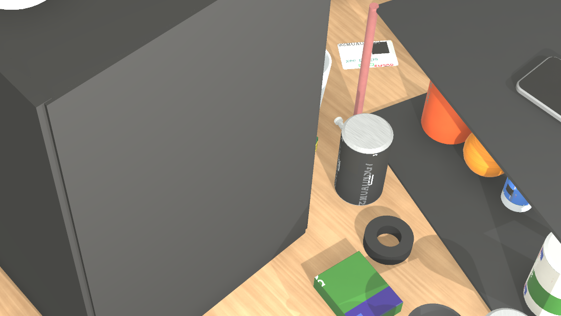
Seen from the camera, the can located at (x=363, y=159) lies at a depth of 1.19 m.
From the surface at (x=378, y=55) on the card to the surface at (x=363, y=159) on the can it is 0.305 m.
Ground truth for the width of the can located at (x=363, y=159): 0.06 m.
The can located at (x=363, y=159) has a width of 0.06 m.
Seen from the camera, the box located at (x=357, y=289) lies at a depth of 1.093 m.
